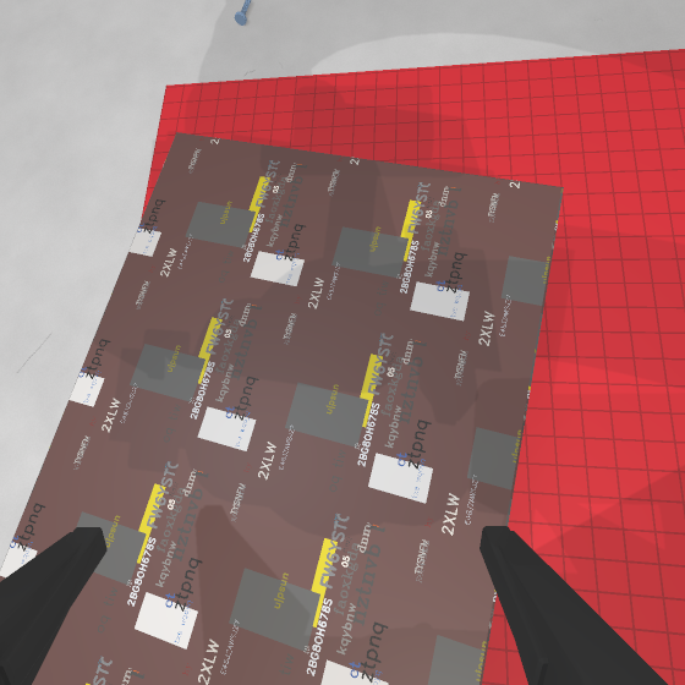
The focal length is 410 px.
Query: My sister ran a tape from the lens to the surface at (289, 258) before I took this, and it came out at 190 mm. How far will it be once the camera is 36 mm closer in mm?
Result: It works out to 154 mm.
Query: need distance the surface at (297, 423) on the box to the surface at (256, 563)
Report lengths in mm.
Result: 55 mm
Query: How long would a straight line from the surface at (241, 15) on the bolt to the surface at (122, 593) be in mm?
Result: 415 mm
